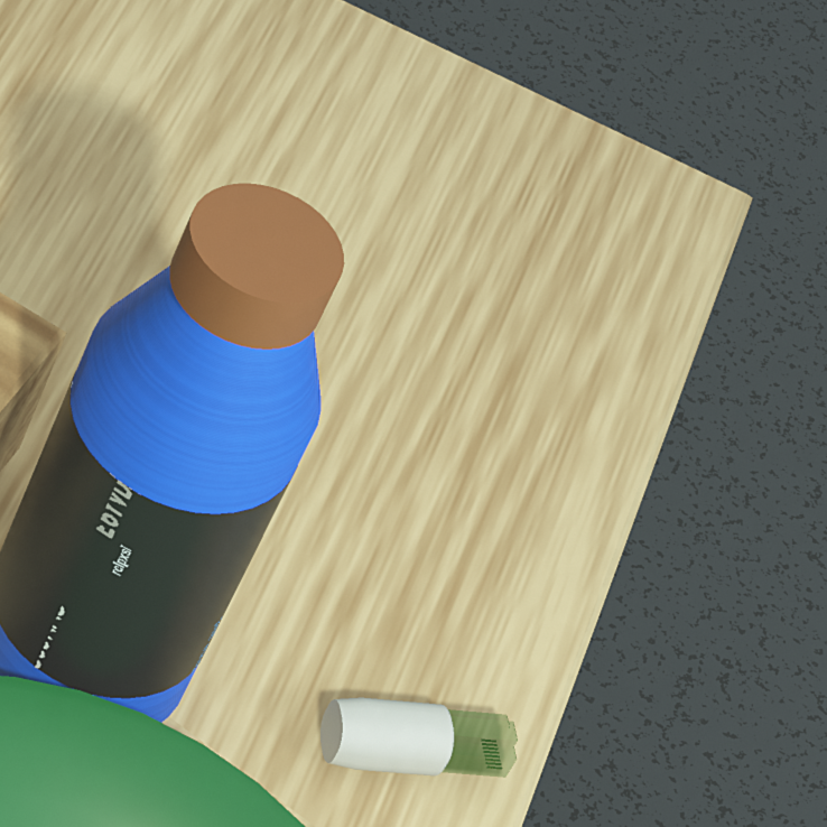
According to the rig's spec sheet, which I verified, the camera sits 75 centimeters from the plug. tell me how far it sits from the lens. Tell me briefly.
75 centimeters from the camera.
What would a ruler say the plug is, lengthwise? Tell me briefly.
4.2 centimeters end to end.
